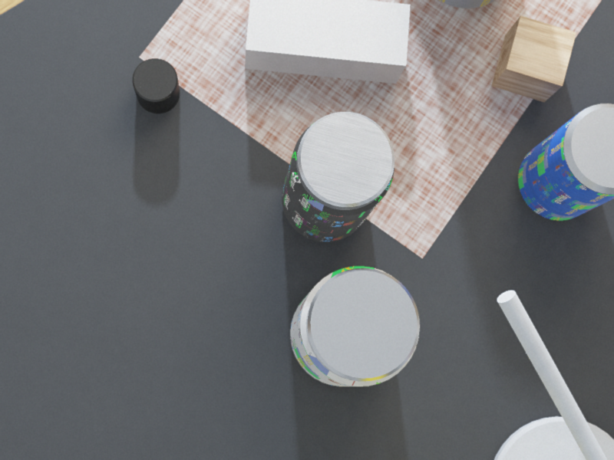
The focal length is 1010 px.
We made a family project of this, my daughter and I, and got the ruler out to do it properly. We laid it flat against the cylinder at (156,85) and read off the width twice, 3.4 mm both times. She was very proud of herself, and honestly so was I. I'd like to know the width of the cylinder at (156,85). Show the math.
3.4 mm can't be right, so I'll go by the picture.
Depth ≈ 77.9 cm
Opposite edges: (135, 91), (177, 80)
Size in pixels = √((177 − 135)² + (91 − 80)²) = 43 px
Actual size = depth × size in pixels / focal length = 77.9 × 43 / 1010 = 3.3 cm
